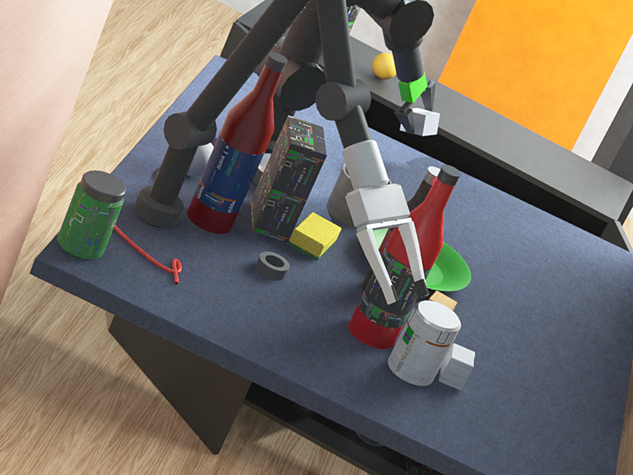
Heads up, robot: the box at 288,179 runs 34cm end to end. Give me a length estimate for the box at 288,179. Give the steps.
Real size = 34.0 cm (from the question)
Answer: 34.0 cm
